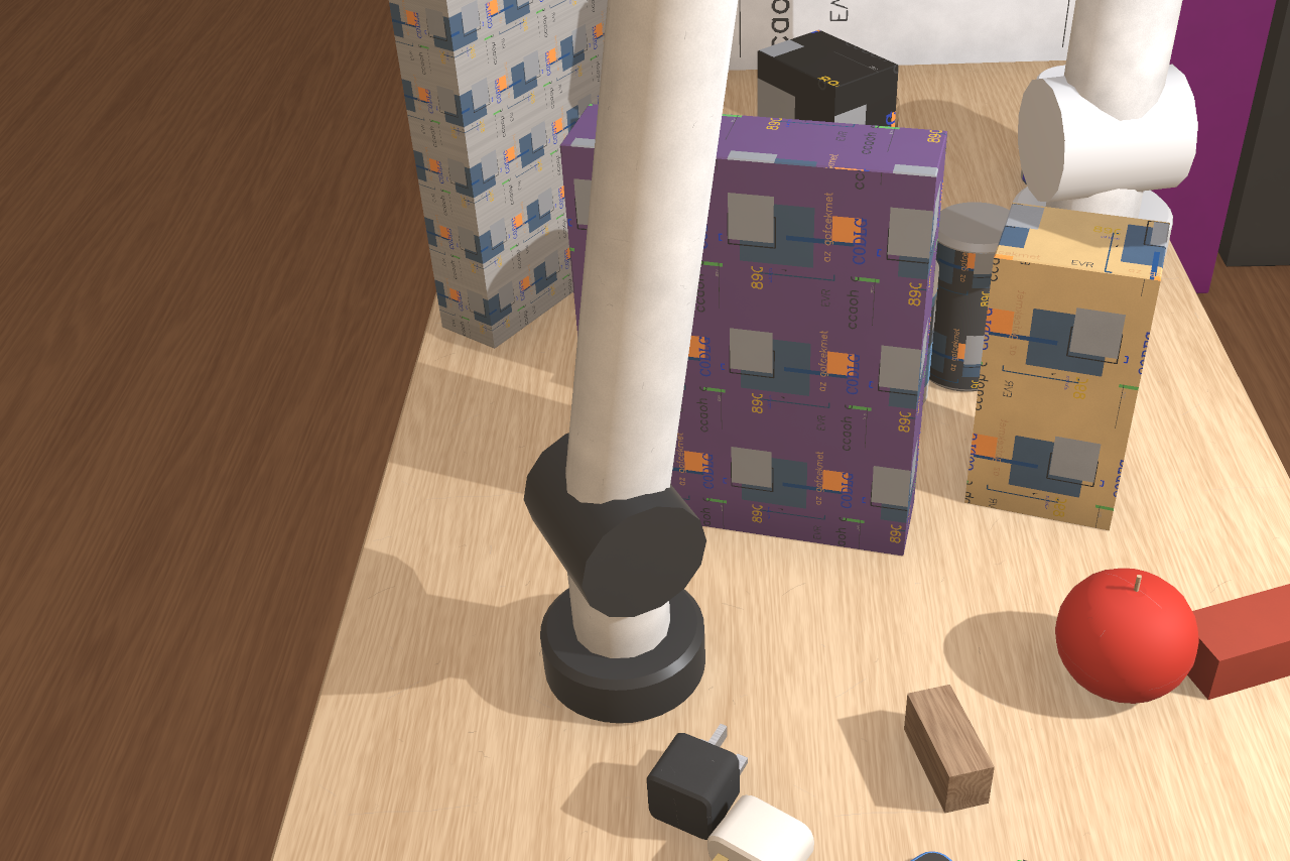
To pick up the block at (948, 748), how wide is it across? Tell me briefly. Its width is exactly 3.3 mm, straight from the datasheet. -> Roughly 3.3 centimeters. The 3.3 mm figure must have the wrong number or unit.
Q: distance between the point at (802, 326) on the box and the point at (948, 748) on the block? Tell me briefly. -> Roughly 24.4 centimeters.
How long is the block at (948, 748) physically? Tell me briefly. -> It's about 6.4 centimeters long.
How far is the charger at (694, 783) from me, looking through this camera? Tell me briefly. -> Around 70.7 centimeters.
